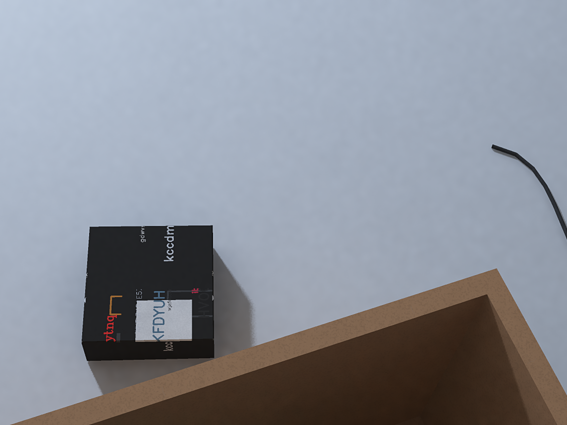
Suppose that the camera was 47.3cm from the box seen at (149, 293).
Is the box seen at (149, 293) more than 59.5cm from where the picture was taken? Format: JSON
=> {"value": false}
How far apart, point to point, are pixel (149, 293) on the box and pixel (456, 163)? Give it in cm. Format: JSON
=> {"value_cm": 20.6}
